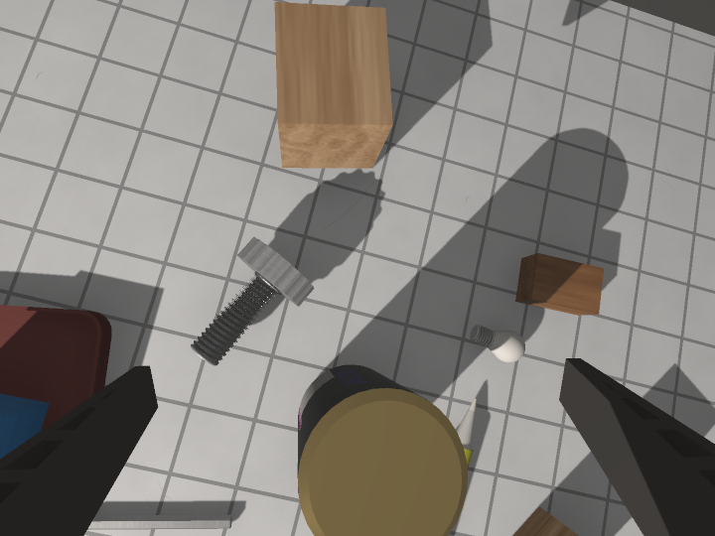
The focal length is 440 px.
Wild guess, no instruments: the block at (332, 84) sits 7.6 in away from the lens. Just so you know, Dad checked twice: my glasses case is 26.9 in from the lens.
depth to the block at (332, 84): 9.5 in
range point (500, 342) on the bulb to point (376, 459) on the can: 5.9 in
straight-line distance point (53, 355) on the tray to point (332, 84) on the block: 9 in
